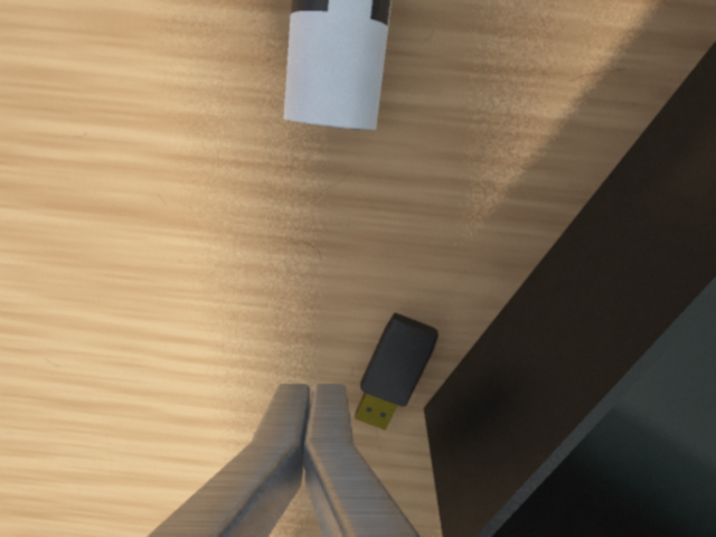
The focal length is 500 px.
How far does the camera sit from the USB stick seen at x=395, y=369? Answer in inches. The camera is 6.6 in from the USB stick seen at x=395, y=369.
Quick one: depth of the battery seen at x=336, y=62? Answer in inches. I'd say 4.8 in.
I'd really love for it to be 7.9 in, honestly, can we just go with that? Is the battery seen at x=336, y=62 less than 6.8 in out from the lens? yes
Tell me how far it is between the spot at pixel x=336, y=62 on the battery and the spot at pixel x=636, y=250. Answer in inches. Around 3.4 in, point to point.
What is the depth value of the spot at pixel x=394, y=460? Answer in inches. Estimated at 7.4 in.
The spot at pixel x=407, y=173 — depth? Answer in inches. Depth: 6.1 in.
